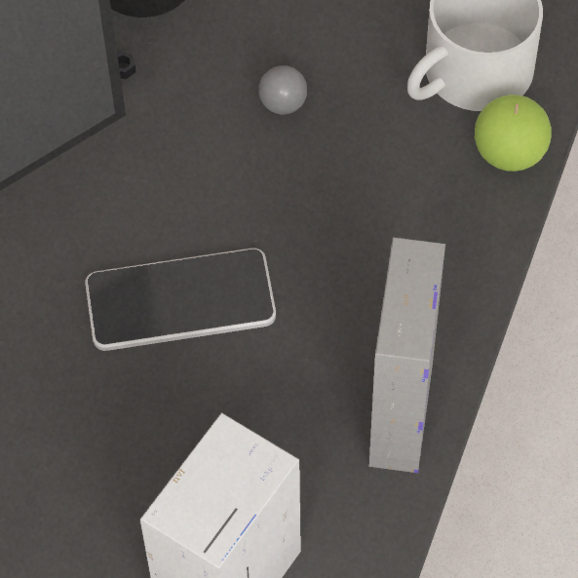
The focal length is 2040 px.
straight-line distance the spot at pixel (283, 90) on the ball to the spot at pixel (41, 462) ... 1.2 feet
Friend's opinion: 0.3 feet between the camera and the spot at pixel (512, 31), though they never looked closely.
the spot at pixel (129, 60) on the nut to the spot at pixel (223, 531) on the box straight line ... 1.7 feet
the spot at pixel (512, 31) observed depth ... 5.6 feet
